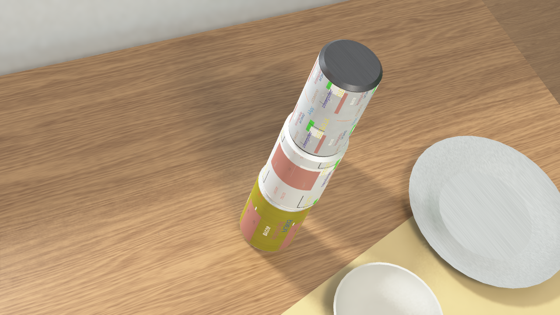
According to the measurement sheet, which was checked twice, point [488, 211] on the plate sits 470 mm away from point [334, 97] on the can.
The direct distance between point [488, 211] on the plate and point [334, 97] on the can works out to 470 mm.
